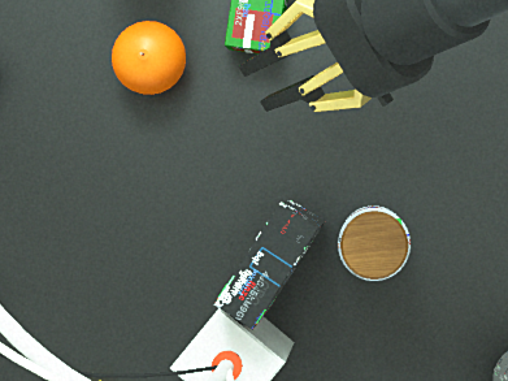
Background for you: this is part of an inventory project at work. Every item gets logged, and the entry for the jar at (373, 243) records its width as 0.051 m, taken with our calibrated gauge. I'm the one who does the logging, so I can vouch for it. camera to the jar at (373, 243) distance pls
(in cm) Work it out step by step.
Physical size ≈ 5.1 cm (your figure)
Opposite edges: (348, 269), (399, 218)
Size in the image = √((399 - 348)² + (269 - 218)²) = 72 px
Focal length ≈ 1280 px
Distance = focal length · physical size / size in the image = 1280 · 5.1 / 72 = 90.7 cm
